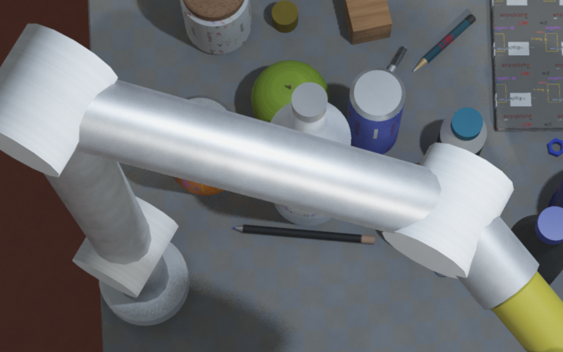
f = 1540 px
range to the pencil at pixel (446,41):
1592 mm
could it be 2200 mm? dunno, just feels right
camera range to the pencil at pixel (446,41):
1592 mm
